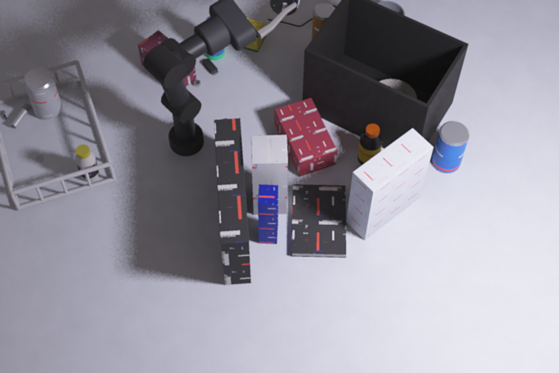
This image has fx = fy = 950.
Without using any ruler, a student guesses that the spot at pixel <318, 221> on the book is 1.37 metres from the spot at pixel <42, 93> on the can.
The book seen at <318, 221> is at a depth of 2.09 metres.
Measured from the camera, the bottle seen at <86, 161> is 2.1 metres away.
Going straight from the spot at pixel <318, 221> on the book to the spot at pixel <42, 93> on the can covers 0.69 metres.
